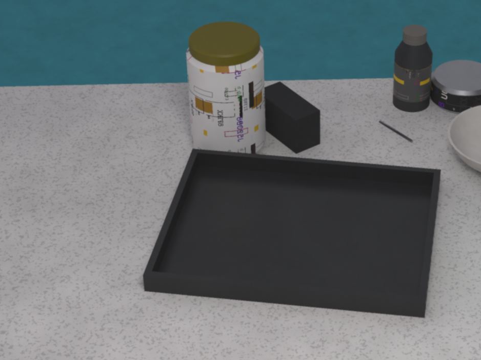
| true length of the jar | 0.5 ft. |
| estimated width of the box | 0.3 ft. |
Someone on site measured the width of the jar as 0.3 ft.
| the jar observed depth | 5.1 ft. |
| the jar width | 0.3 ft. |
